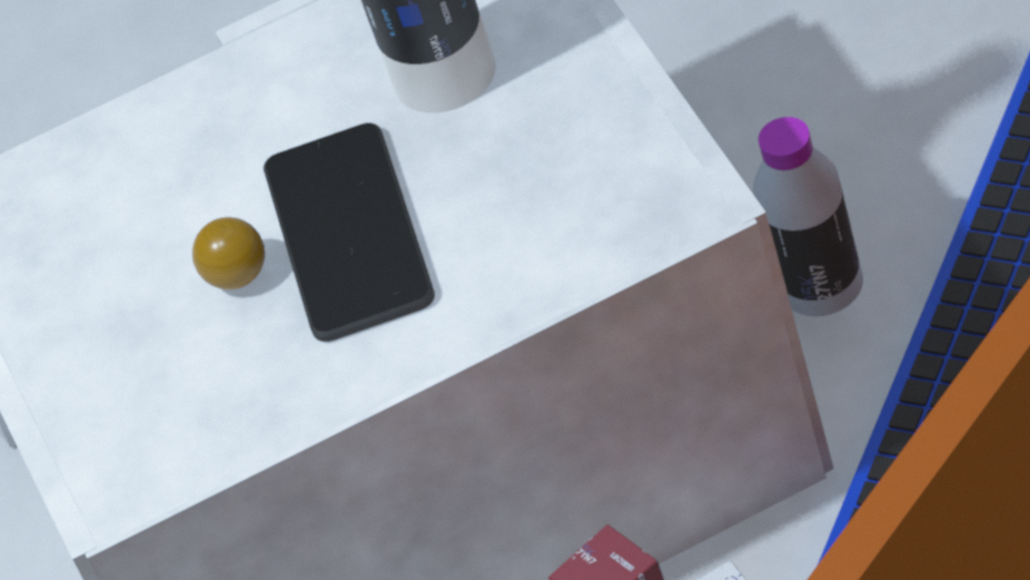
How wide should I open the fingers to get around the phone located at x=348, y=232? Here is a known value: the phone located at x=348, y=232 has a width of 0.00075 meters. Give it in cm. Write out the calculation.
0.00075 meters can't be right, so I'll go by the picture.
Distance from the camera ≈ 218.8 cm
Edge pixels: (287, 252), (408, 212)
Size in the image = √((408 - 287)² + (252 - 212)²) = 127 px
Focal length ≈ 4020 px
Physical size = distance from the camera · size in the image / focal length = 218.8 · 127 / 4020 = 6.9 cm
